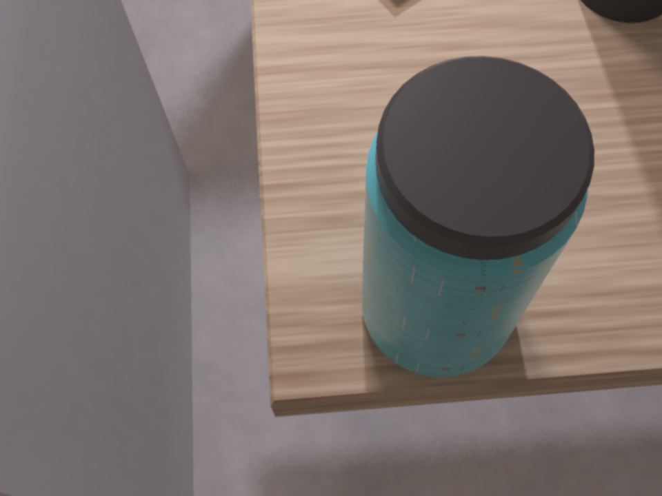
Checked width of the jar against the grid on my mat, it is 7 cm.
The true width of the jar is 7 cm.
